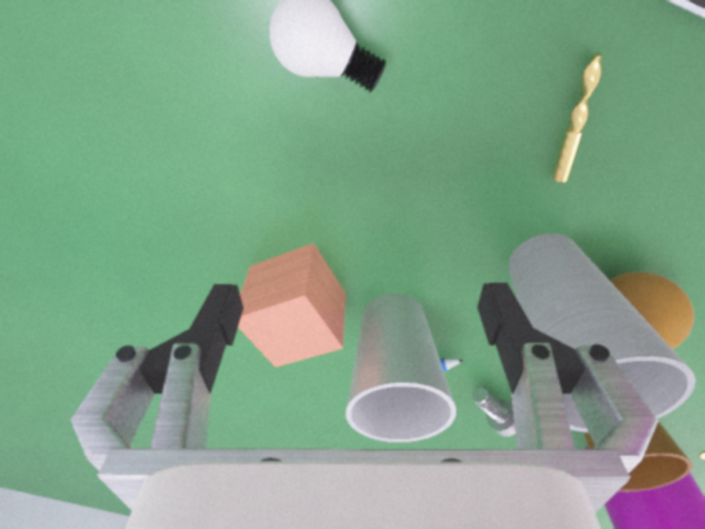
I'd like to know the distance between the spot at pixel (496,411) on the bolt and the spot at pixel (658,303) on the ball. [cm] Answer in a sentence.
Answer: I get 17.4 cm.
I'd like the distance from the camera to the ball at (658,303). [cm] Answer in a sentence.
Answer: The ball at (658,303) sits about 24.9 cm away.
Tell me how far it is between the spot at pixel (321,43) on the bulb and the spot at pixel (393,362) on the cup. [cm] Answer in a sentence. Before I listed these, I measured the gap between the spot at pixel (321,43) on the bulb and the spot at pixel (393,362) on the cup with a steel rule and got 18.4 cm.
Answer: I get 18.4 cm.
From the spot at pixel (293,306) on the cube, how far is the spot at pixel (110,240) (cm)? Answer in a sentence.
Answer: I get 15.1 cm.
